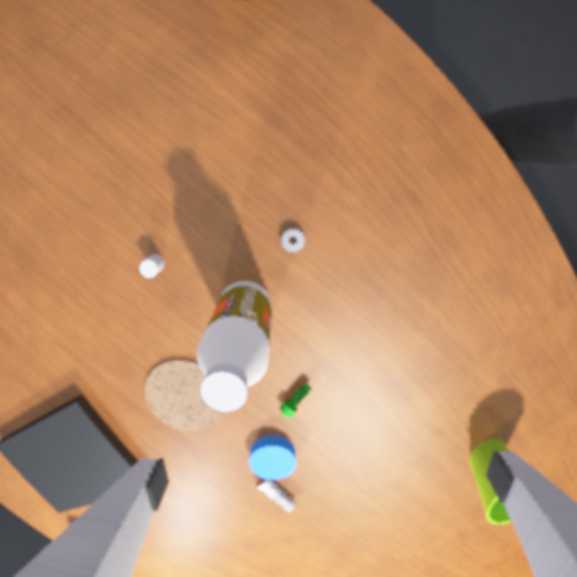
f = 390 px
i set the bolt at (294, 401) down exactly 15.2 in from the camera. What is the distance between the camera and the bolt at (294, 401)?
15.2 in
